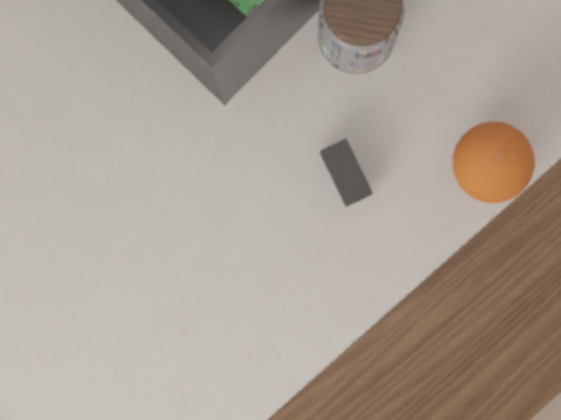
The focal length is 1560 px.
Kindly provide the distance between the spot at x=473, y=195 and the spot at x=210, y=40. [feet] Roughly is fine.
1
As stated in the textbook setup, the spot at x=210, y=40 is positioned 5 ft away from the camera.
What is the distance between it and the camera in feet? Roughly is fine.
5
